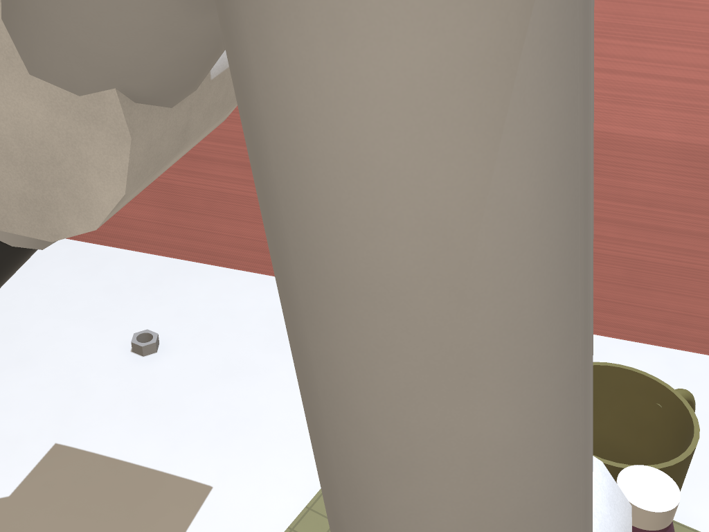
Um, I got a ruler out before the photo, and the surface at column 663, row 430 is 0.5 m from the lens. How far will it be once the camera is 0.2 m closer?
0.3 m
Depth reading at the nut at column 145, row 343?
0.646 m
